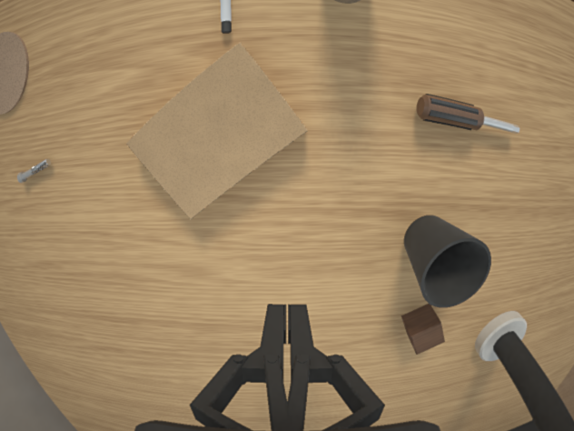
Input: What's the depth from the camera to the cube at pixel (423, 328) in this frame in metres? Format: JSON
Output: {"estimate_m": 0.321}
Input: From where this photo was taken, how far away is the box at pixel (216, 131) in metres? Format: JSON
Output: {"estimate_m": 0.243}
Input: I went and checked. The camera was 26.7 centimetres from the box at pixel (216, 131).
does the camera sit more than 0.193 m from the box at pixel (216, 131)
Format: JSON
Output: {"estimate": true}
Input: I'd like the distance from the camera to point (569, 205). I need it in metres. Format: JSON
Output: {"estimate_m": 0.335}
